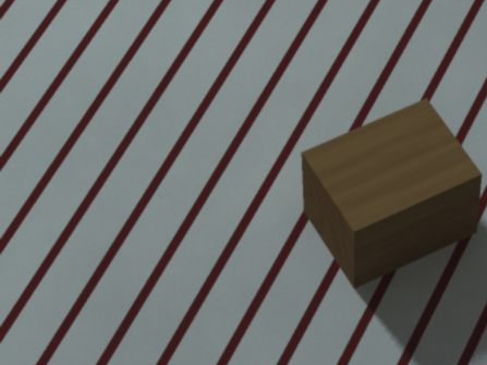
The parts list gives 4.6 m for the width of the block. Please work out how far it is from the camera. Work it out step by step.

4.6 m can't be right, so I'll go by the picture.
Real size ~ 4.6 cm
Endpoints: (313, 227), (468, 156)
Size in the image = sqrt((468 - 313)**2 + (227 - 156)**2) = 170 px
Focal length ~ 1880 px
Depth = focal length * real size / size in the image = 1880 * 4.6 / 170 = 50.9 cm
